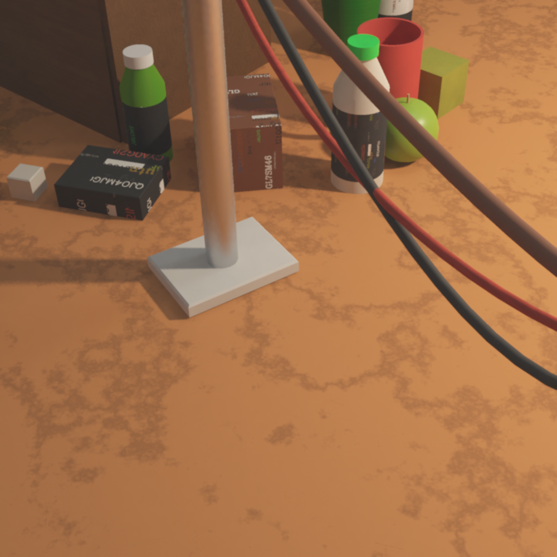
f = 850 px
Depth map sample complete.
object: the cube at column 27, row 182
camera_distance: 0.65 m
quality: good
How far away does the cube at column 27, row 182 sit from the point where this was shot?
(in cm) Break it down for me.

Depth ≈ 65.0 cm (given)
No estimate is needed, so the answer is 65.0 cm.
